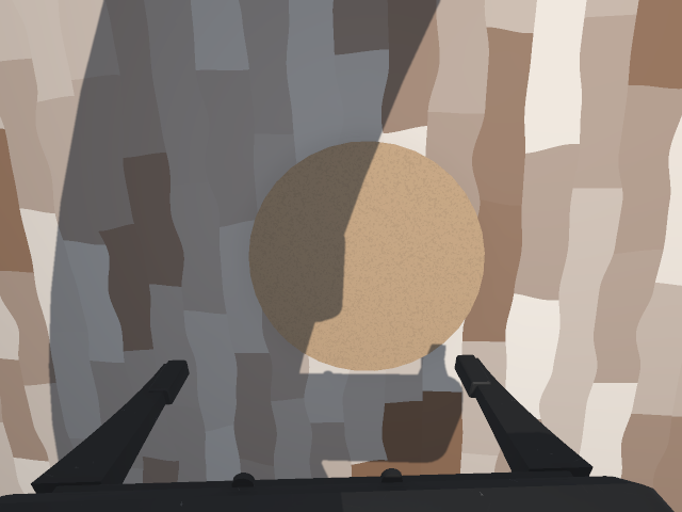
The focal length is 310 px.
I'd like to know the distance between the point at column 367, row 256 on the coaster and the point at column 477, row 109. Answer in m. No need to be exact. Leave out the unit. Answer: 0.08
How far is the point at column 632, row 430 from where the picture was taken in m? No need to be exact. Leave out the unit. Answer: 0.15
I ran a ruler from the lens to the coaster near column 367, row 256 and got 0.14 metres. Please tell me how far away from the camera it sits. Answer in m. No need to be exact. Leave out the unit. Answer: 0.14
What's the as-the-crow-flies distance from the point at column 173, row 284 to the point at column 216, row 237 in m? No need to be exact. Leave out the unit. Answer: 0.03
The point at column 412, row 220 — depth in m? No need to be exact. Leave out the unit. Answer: 0.14
